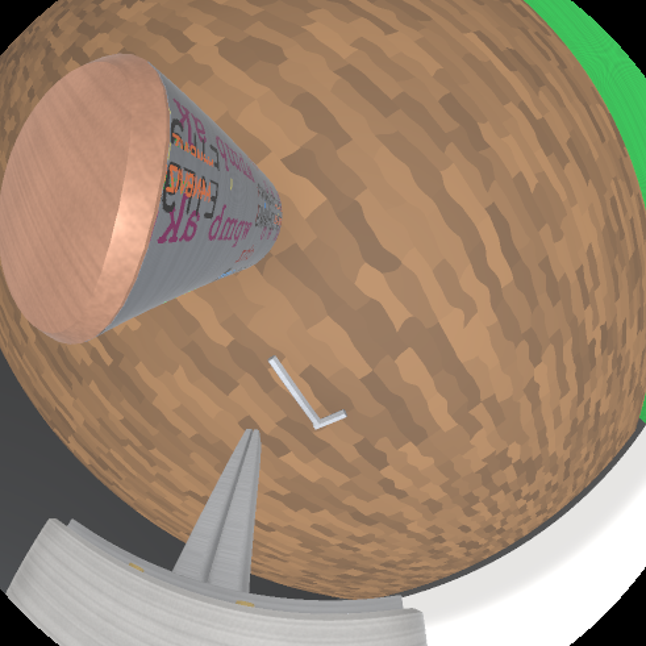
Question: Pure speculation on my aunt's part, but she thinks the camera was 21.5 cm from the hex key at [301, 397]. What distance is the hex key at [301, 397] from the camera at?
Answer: 17.1 cm

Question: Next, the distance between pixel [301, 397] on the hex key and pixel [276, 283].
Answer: 7.9 cm

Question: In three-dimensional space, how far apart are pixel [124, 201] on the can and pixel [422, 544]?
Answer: 46.8 cm

